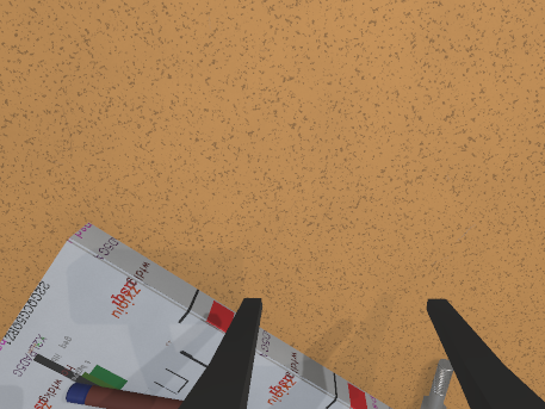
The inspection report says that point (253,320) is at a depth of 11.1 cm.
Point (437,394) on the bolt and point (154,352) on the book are 12.2 cm apart.
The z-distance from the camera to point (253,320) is 11.1 cm.
